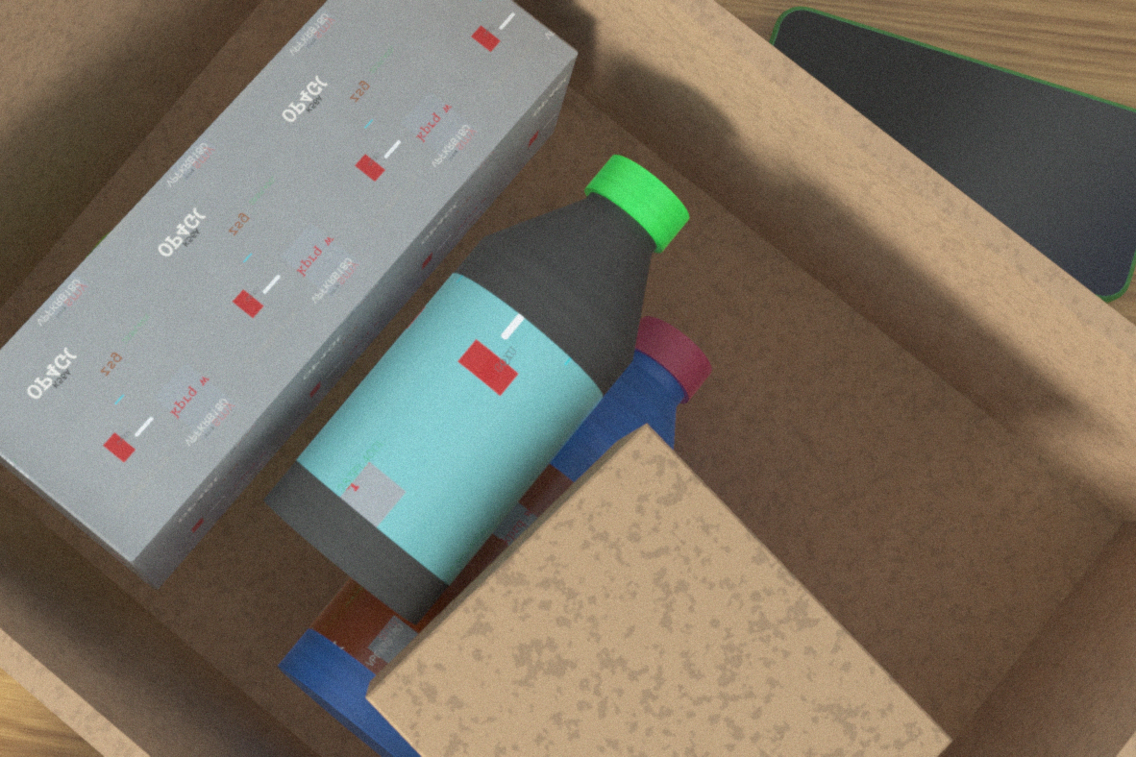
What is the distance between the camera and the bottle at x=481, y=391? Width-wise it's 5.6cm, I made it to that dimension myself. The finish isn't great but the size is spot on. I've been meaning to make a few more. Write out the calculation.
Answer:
True size: about 5.6 cm (from the question)
Edge pixels: (422, 309), (572, 434)
Size in the image = sqrt((572 - 422)^2 + (434 - 309)^2) = 195 px
Focal length: about 1770 px
Depth = focal length * true size / size in the image = 1770 * 5.6 / 195 = 50.8 cm
